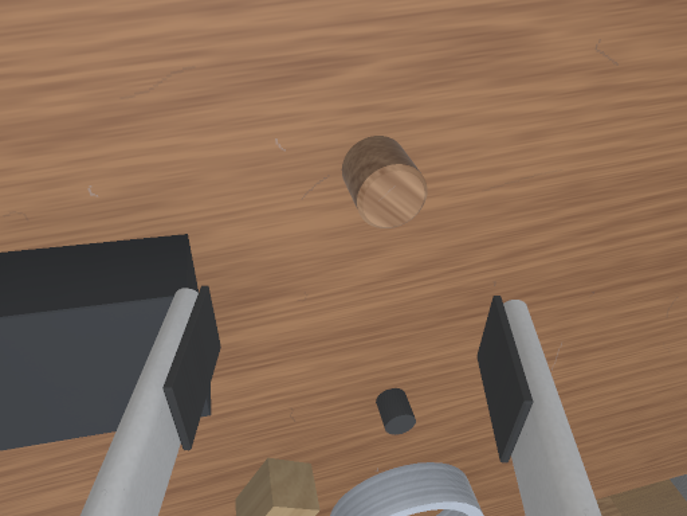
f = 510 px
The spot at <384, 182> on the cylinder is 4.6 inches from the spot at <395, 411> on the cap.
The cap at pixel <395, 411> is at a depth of 8.4 inches.
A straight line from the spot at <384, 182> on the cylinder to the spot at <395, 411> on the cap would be 4.6 inches long.
